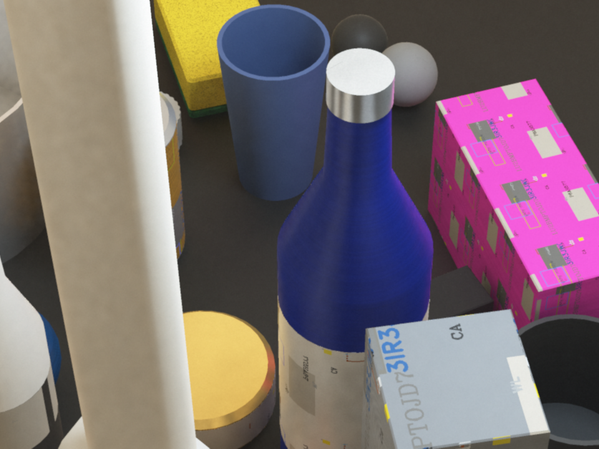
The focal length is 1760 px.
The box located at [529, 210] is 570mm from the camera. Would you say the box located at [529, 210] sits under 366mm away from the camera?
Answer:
Nope
